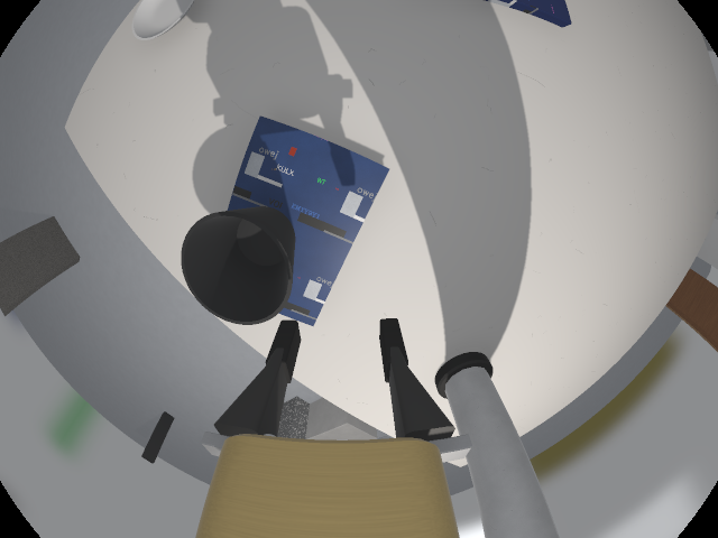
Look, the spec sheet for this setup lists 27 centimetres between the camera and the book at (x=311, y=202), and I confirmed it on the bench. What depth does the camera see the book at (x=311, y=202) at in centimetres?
That's 27 centimetres.
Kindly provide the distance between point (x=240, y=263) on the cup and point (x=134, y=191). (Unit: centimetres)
It comes to 22 centimetres.
